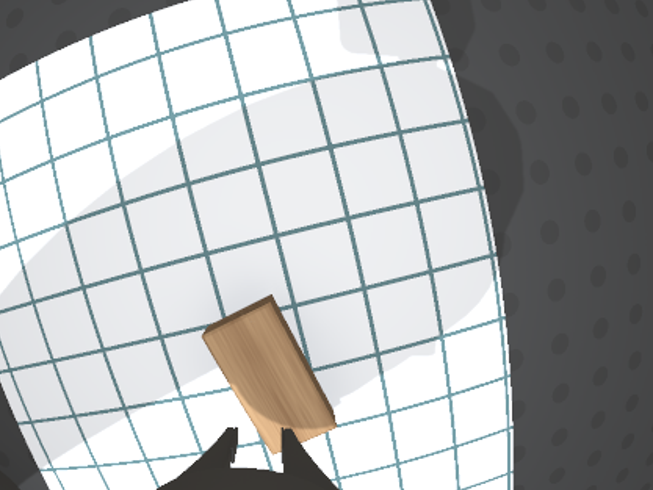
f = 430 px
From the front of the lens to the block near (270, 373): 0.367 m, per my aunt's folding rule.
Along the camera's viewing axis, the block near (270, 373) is 0.367 m out.
